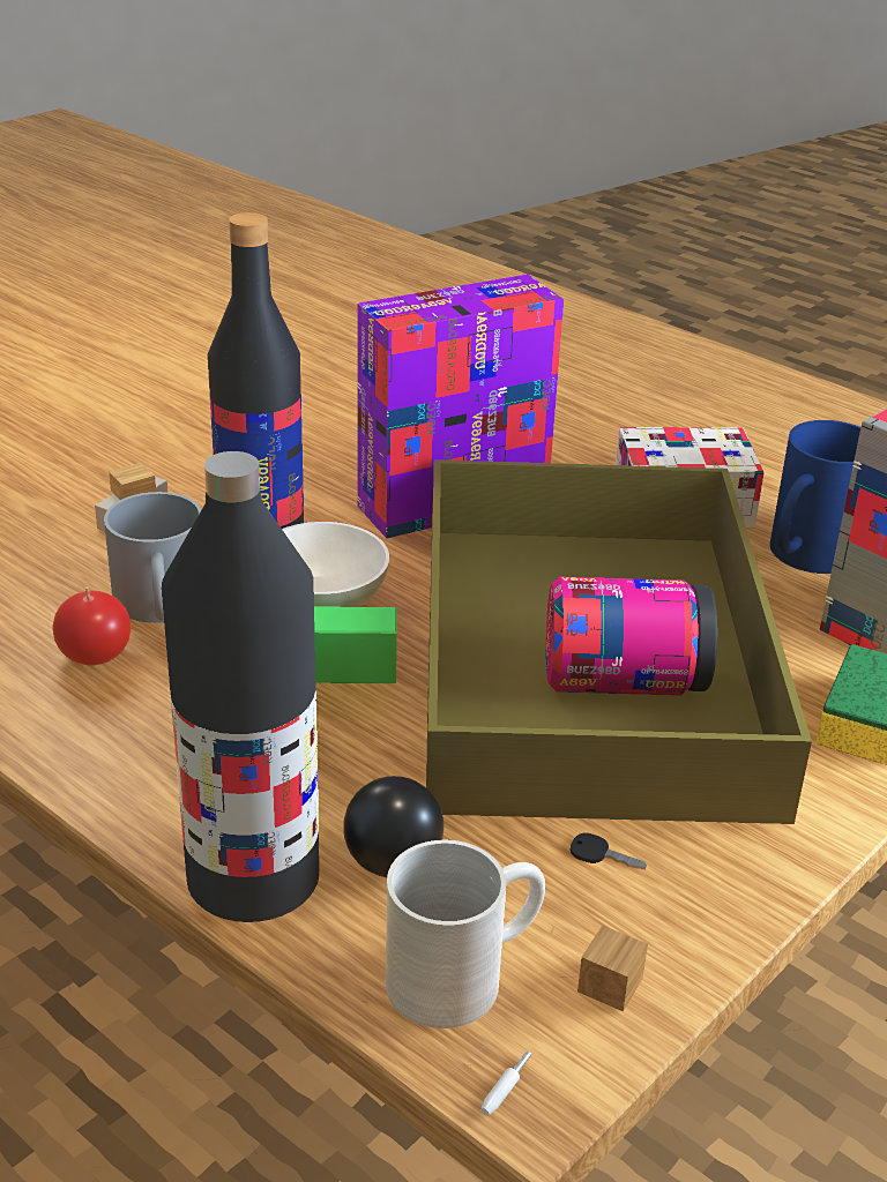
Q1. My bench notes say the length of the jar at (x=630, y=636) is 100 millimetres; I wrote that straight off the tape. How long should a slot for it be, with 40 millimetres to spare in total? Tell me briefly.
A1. Going by the figure you gave, it's 140 millimetres.

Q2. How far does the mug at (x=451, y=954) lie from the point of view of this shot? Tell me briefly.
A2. That's 685 millimetres.

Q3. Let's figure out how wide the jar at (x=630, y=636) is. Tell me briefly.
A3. 68 millimetres

